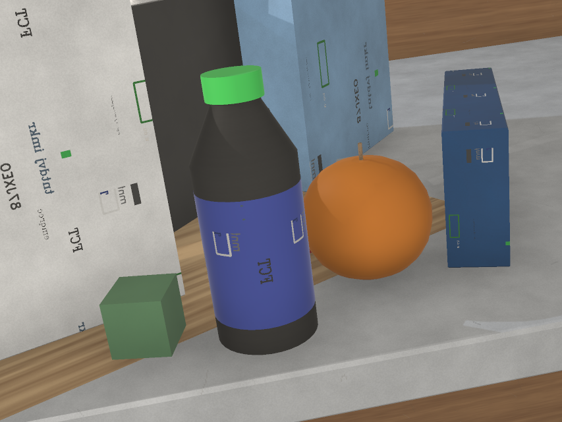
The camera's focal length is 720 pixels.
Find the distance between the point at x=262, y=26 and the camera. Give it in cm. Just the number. 57.4
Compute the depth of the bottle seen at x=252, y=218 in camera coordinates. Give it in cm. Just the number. 34.8
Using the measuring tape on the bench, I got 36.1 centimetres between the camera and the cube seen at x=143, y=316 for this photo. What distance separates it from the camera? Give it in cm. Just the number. 36.1
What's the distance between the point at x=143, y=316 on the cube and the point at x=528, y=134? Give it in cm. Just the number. 44.1
